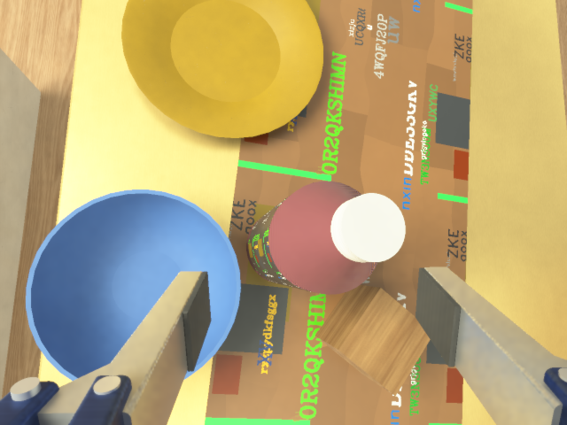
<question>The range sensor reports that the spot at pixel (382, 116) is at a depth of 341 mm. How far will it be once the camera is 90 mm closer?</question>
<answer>251 mm</answer>
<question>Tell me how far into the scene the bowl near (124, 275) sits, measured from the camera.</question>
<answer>272 mm</answer>
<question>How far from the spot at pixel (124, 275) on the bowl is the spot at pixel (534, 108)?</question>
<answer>419 mm</answer>
